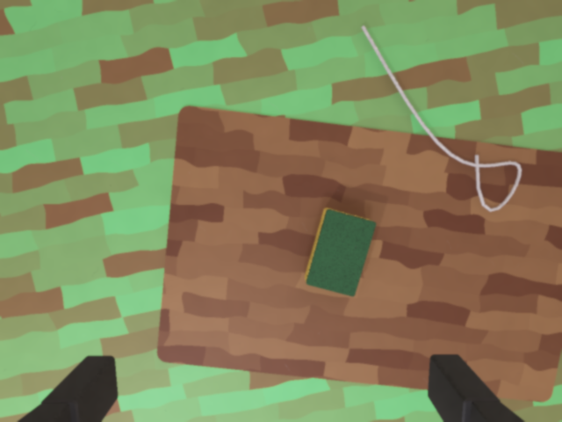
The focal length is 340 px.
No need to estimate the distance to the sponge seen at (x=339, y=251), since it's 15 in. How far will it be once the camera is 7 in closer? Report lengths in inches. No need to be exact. 8 in
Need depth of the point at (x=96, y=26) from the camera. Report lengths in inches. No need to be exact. 15 in
